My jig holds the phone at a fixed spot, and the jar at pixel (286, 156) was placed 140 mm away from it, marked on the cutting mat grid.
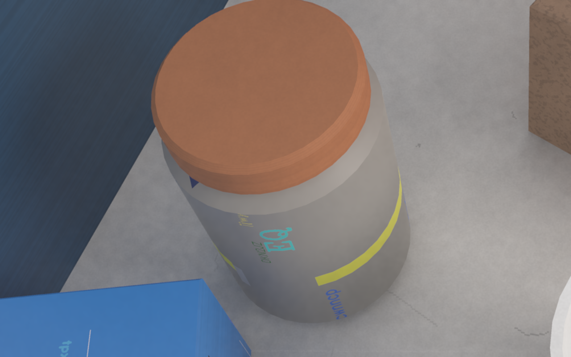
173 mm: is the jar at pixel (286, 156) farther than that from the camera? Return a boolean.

False

